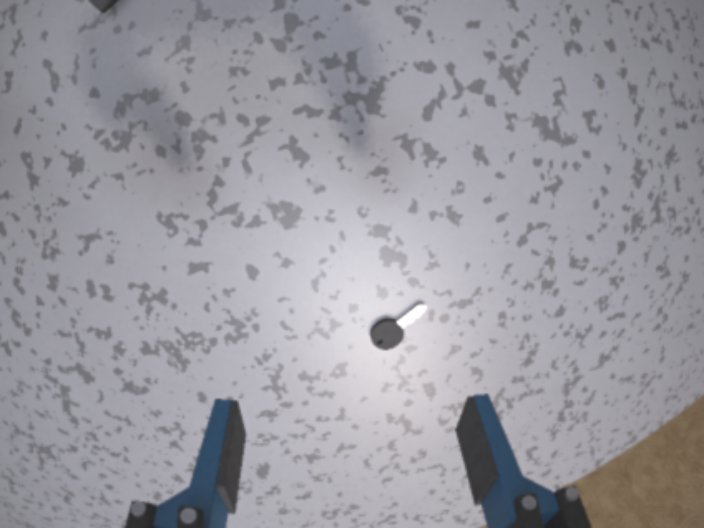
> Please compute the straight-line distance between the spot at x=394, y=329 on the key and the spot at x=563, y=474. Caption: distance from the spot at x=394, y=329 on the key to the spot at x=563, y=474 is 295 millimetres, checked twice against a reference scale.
295 millimetres
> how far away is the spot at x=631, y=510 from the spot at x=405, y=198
~609 millimetres
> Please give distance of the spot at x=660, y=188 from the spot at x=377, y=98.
~218 millimetres
